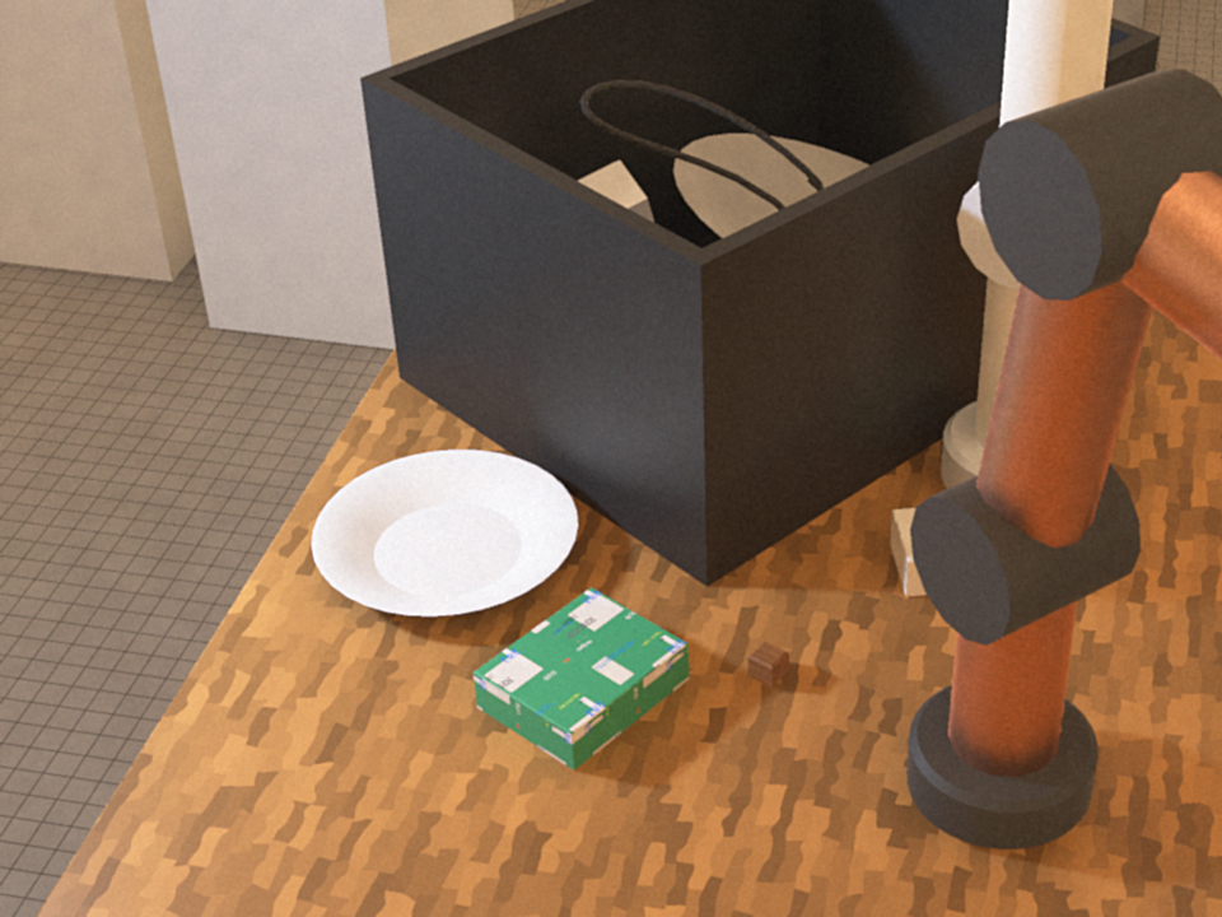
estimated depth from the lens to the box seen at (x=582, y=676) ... 105.9 cm
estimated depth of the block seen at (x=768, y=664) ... 108.7 cm
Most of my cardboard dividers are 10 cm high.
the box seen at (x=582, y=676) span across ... 9.6 cm
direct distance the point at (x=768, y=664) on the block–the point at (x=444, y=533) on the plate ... 23.3 cm
